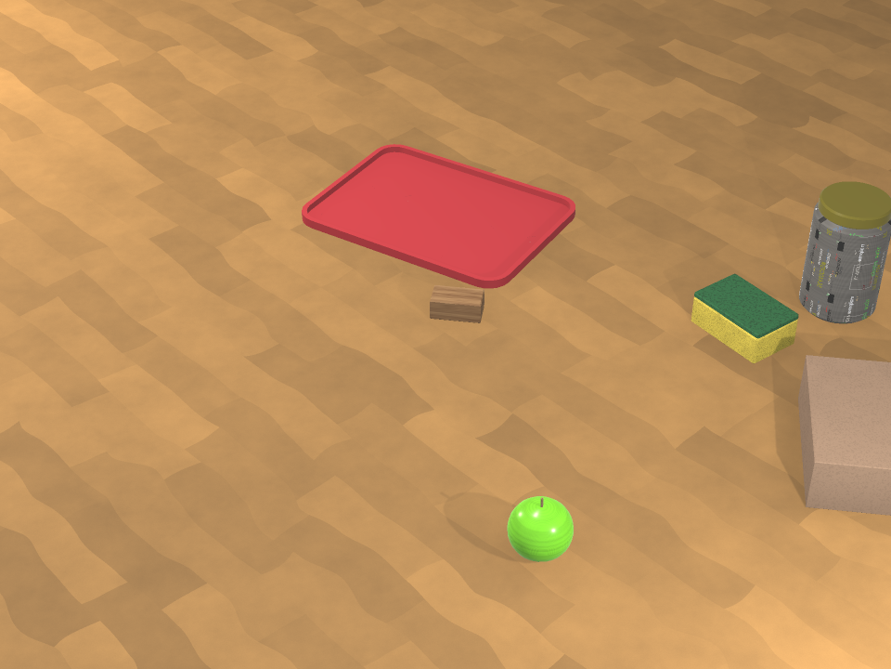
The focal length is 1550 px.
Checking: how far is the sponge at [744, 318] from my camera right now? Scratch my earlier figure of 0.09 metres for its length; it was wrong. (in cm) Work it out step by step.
True size: about 11.2 cm
Endpoints: (701, 289), (786, 346)
Apparent size = sqrt((786 - 701)^2 + (346 - 289)^2) = 102 px
Depth = focal length * true size / apparent size = 1550 * 11.2 / 102 = 170.2 cm
